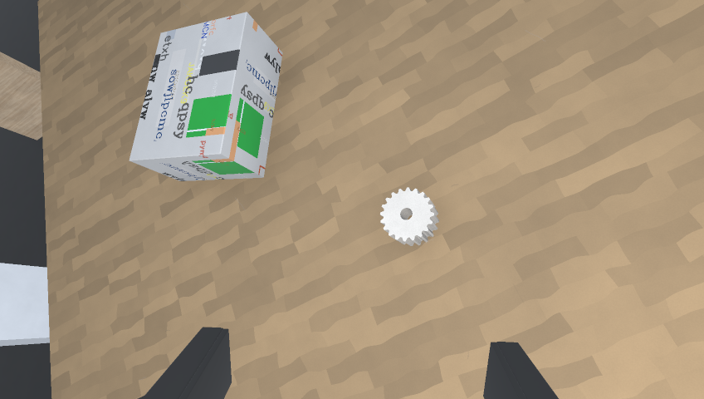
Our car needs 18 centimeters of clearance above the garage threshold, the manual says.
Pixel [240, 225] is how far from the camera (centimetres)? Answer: 38.2
